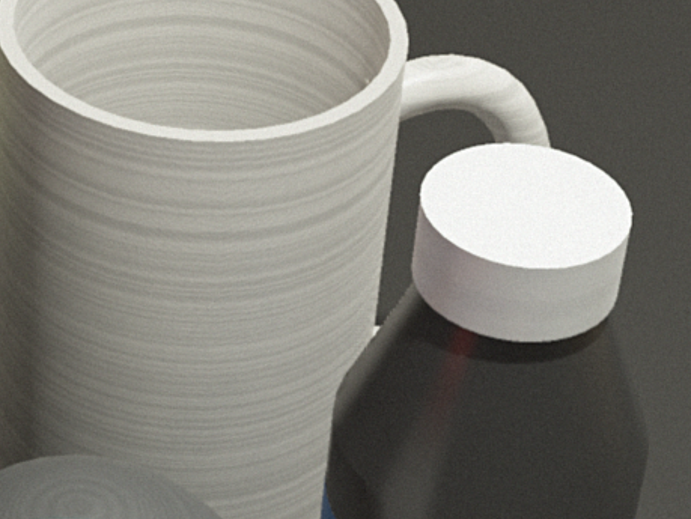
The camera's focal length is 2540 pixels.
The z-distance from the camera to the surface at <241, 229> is 42.9 centimeters.
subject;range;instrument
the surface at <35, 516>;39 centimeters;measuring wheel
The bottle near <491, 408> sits 35.2 centimeters from the camera.
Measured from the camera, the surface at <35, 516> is 39 centimeters away.
